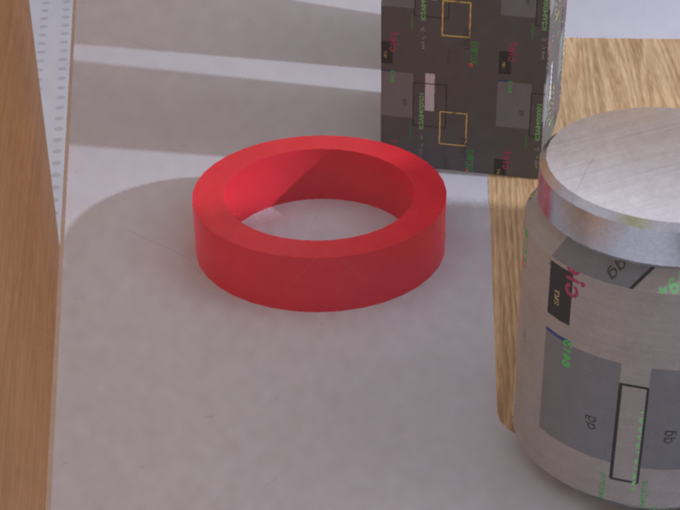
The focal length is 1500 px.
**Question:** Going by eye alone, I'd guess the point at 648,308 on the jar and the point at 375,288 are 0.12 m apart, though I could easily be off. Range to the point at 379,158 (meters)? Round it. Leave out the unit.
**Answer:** 0.62

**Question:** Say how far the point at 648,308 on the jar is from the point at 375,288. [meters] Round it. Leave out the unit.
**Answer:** 0.16

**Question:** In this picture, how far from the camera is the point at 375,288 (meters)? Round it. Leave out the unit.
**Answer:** 0.57

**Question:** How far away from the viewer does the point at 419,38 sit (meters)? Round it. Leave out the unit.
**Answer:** 0.63

